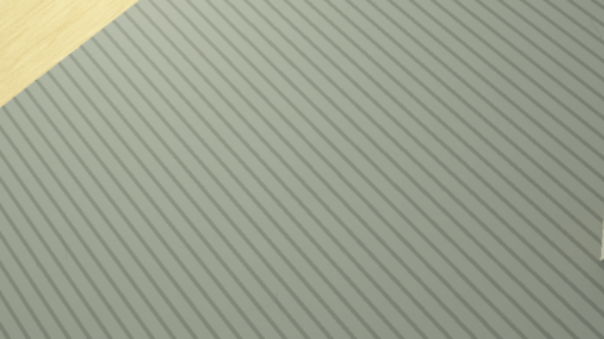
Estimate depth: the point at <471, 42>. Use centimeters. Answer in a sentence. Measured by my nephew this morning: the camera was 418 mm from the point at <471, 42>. The distance from the camera to the point at <471, 42> is 41.8 cm.
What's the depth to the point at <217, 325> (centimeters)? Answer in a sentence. Measured from the camera, the point at <217, 325> is 36.8 cm away.
